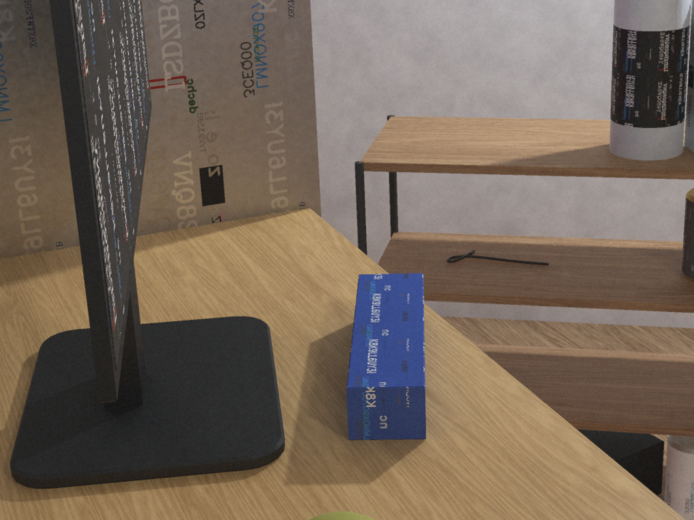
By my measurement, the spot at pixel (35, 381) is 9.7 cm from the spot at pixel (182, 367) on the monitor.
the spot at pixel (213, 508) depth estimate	72.1 cm.
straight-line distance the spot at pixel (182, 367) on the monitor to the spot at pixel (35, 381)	9.7 cm.
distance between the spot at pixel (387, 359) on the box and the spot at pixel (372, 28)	215.8 cm.
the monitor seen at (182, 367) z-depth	87 cm.
